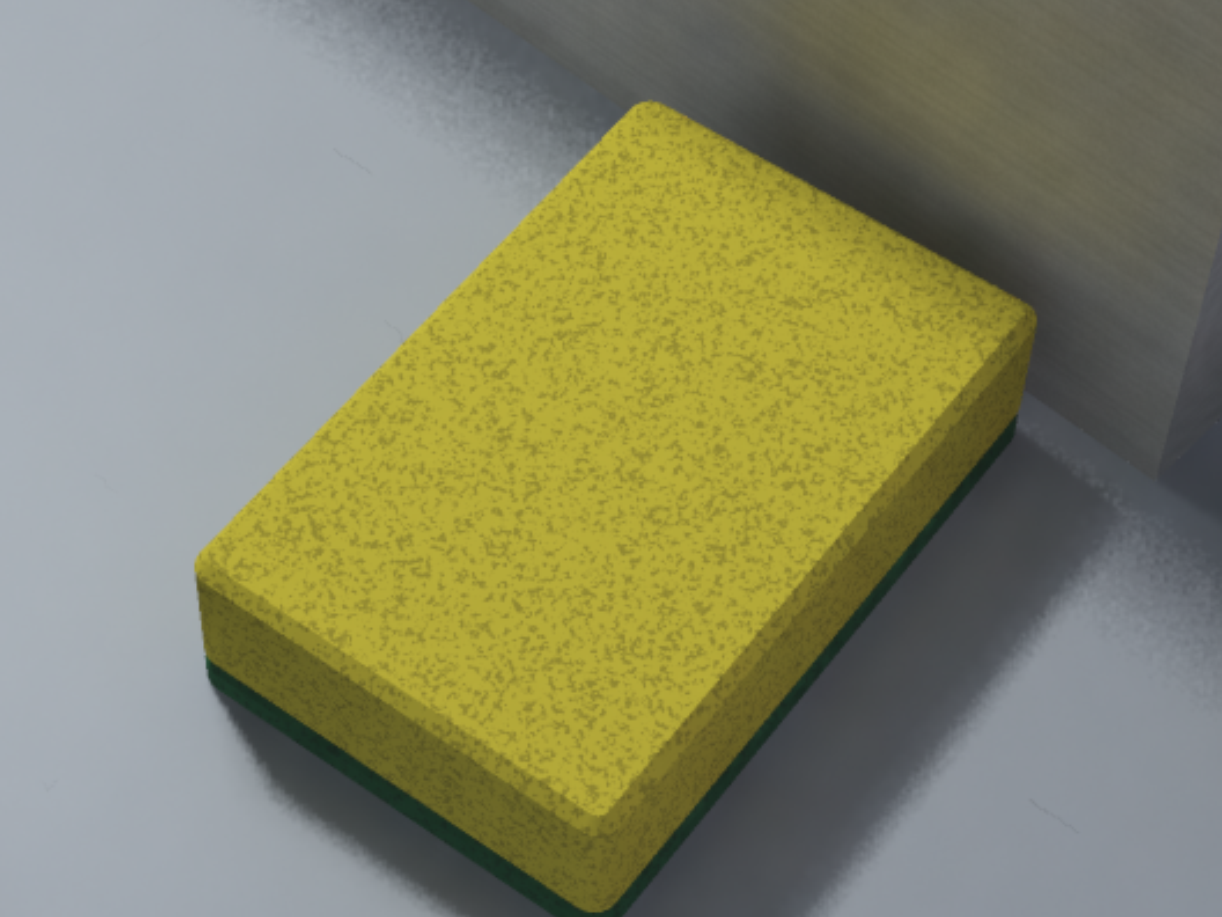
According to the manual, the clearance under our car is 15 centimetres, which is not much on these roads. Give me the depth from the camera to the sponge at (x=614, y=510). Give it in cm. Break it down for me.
Physical size ≈ 11.5 cm
Edge pixels: (367, 787), (843, 205)
Apparent size = √((843 - 367)² + (787 - 205)²) = 752 px
Focal length ≈ 3410 px
Distance = focal length · physical size / apparent size = 3410 · 11.5 / 752 = 52.1 cm
